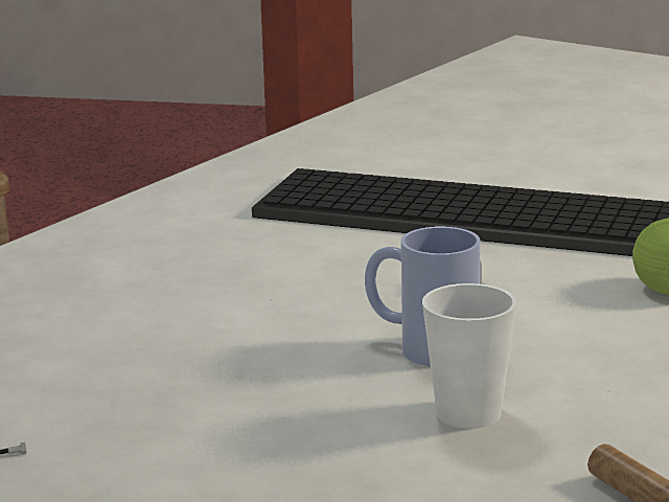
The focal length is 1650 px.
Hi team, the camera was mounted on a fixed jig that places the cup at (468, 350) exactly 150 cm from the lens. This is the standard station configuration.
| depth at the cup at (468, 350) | 150 cm |
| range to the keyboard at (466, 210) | 203 cm |
